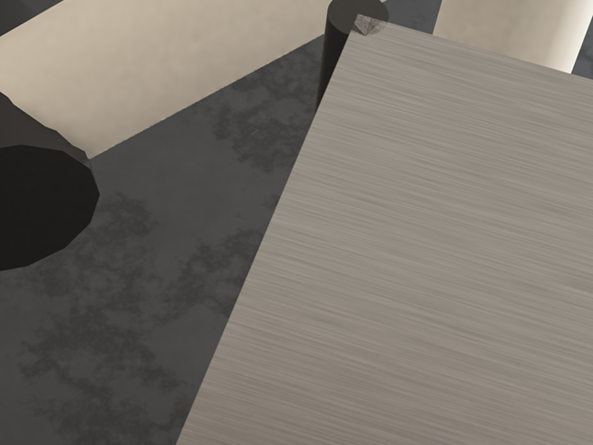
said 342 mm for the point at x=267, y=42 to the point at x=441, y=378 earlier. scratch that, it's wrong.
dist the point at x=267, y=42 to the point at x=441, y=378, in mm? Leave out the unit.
356
